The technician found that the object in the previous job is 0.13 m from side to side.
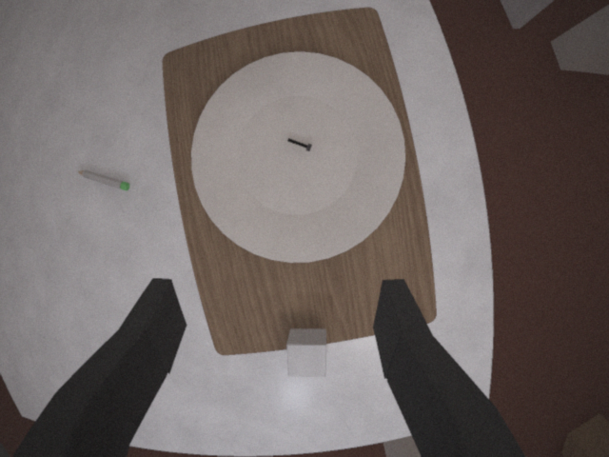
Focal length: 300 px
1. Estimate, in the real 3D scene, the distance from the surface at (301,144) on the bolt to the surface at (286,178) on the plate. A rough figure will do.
0.04 m
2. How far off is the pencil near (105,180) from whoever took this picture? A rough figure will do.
0.3 m
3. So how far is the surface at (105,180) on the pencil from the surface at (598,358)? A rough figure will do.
2.6 m
